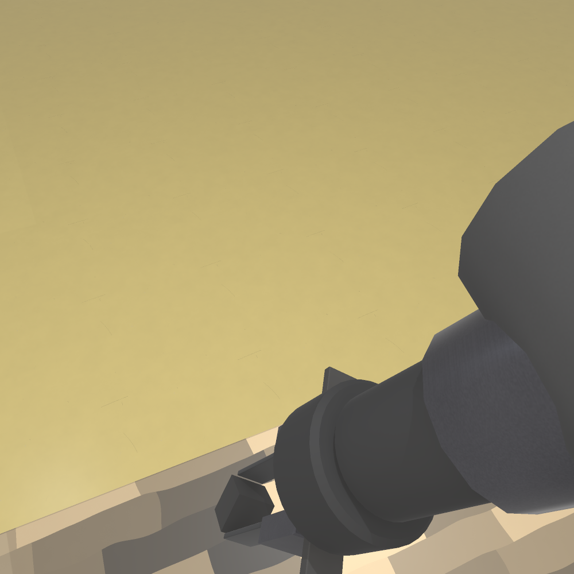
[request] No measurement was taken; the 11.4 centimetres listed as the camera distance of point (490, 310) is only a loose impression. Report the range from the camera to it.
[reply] 15.4 centimetres
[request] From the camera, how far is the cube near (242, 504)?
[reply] 31.6 centimetres
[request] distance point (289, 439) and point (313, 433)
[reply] 2 centimetres
